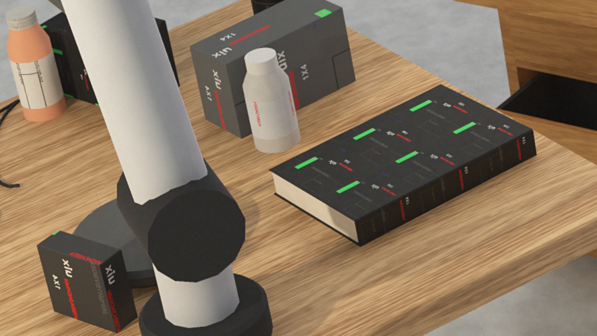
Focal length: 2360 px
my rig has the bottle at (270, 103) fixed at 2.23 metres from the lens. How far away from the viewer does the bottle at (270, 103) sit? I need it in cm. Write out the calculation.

Distance = 223.0 cm (given)
So the depth is 223.0 cm.
